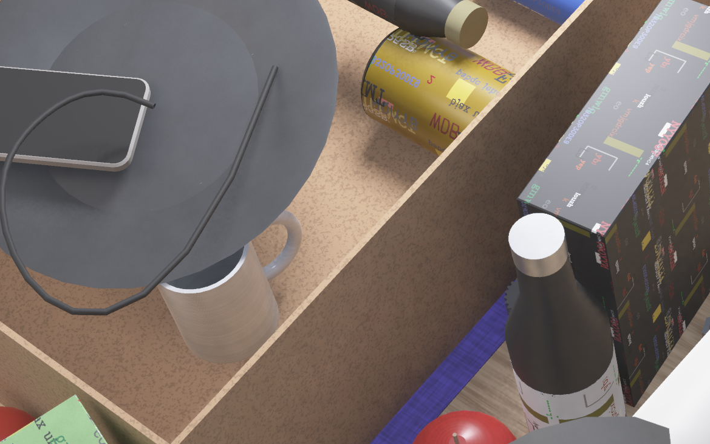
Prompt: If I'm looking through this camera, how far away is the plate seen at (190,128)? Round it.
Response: 135 cm

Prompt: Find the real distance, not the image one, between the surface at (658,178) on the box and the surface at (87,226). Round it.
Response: 39 cm

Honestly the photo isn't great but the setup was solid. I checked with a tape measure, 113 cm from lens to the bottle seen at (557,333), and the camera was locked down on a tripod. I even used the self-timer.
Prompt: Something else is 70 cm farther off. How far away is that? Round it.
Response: 183 cm

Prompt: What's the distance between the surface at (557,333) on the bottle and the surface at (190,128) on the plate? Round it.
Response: 33 cm

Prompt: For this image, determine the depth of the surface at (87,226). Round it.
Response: 133 cm

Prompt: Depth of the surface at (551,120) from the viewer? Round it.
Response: 129 cm

